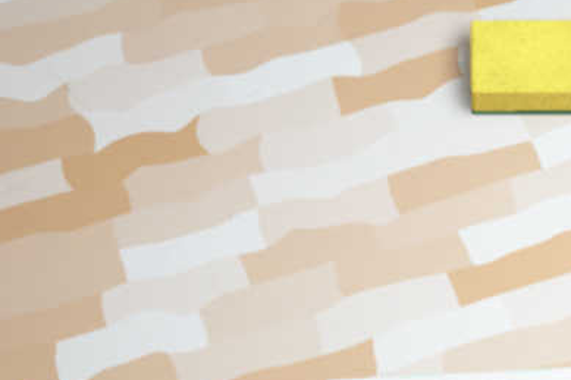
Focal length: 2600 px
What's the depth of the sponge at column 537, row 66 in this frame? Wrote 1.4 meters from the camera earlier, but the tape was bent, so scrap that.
2.05 meters.
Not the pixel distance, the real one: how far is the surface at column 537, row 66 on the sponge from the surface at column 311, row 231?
0.22 meters.
